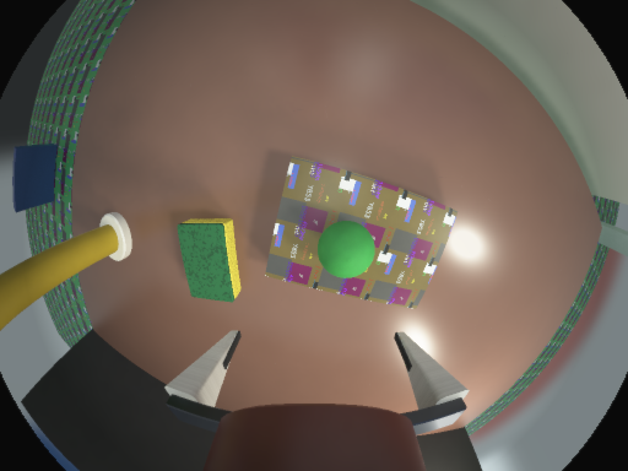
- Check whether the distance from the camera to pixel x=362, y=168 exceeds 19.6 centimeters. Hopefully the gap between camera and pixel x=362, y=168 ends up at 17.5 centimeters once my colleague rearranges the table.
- Yes.
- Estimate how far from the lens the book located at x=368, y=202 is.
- 22.2 centimeters.
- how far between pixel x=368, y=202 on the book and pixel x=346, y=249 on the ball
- 7.1 centimeters.
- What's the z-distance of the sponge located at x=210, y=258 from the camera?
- 24.4 centimeters.
